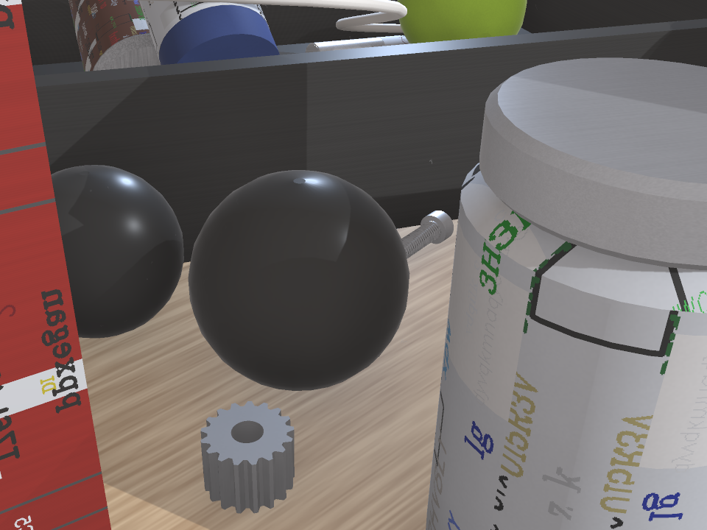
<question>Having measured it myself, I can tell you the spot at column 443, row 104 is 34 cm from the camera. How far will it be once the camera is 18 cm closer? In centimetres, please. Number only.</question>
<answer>16</answer>
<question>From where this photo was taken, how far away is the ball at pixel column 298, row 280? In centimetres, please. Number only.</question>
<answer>22.9</answer>
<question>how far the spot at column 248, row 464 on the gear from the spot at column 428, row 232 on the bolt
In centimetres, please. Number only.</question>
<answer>15.1</answer>
